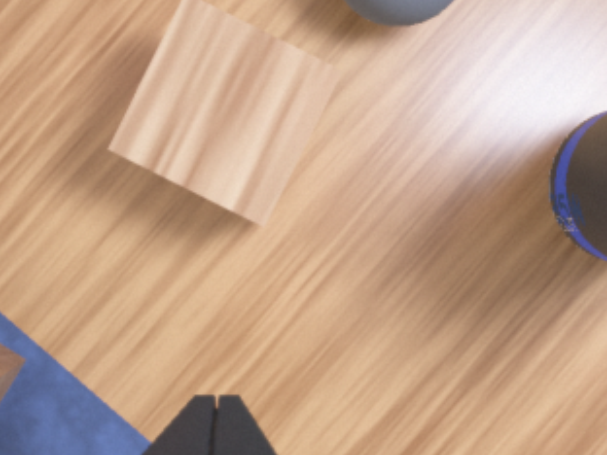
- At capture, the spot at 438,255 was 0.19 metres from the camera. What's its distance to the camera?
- 0.19 metres
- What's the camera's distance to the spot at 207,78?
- approximately 0.151 metres
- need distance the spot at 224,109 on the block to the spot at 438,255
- approximately 0.07 metres
